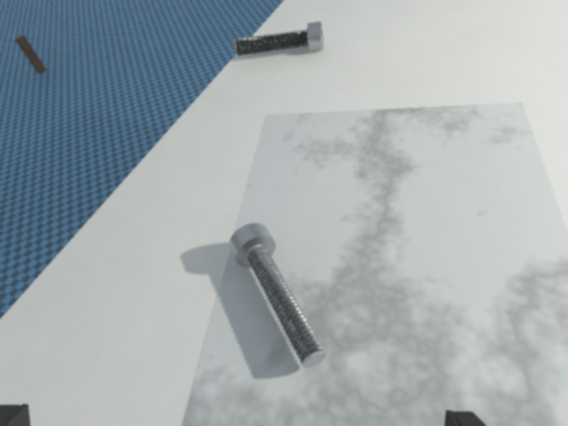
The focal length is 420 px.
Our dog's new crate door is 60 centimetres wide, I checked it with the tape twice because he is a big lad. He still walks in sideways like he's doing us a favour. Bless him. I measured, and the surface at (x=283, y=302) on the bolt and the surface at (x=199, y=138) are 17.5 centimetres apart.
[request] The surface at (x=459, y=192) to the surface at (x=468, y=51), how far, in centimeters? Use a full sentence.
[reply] The Euclidean distance from the surface at (x=459, y=192) to the surface at (x=468, y=51) measures 15.8 centimetres.
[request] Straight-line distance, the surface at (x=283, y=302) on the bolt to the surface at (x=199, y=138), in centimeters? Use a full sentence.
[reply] In the real scene, the surface at (x=283, y=302) on the bolt and the surface at (x=199, y=138) are separated by 17.5 centimetres, point to point.
